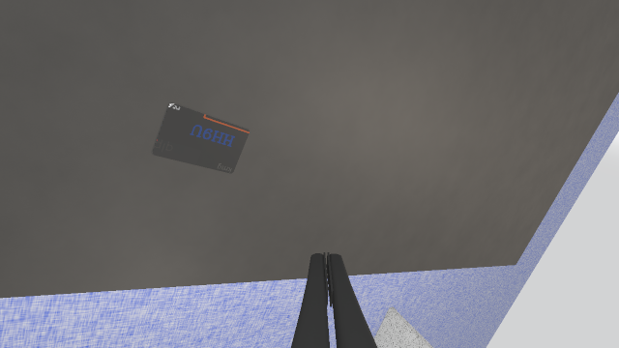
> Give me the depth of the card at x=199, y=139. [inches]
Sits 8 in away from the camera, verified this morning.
8 in.
